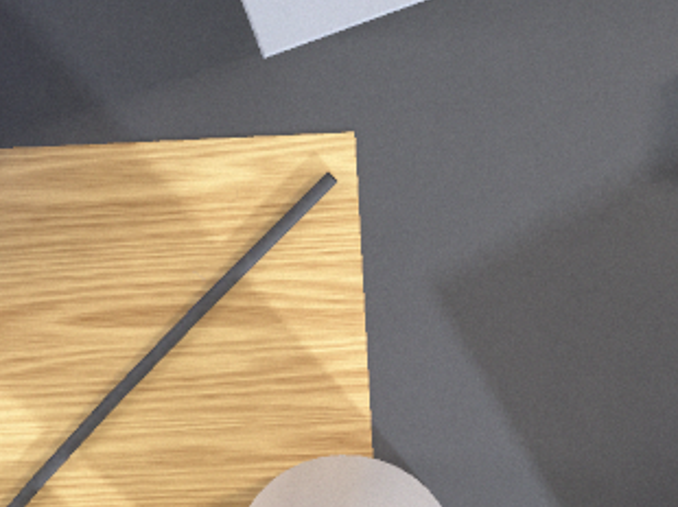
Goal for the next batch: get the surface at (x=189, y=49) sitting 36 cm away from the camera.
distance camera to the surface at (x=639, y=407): 35.9 cm
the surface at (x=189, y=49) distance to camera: 34 cm
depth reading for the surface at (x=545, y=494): 36.8 cm
